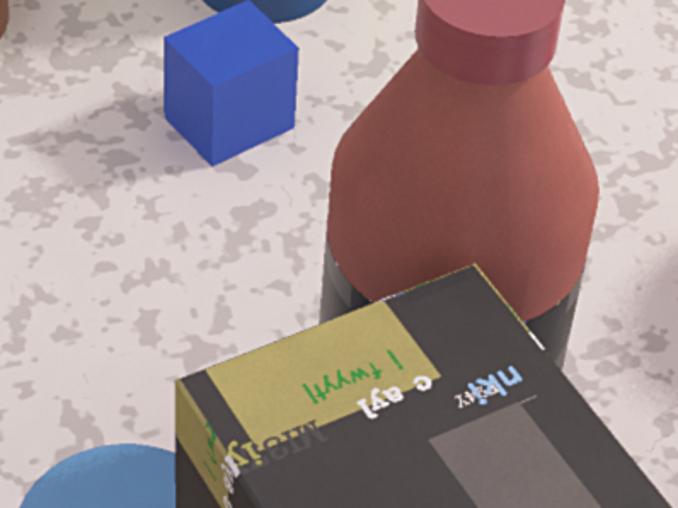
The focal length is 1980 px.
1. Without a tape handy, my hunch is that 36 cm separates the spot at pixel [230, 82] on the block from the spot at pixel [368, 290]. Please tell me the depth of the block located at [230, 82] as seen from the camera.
About 59.9 cm
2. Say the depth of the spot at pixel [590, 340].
About 57.9 cm
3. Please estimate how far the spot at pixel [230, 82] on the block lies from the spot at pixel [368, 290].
About 17.4 cm
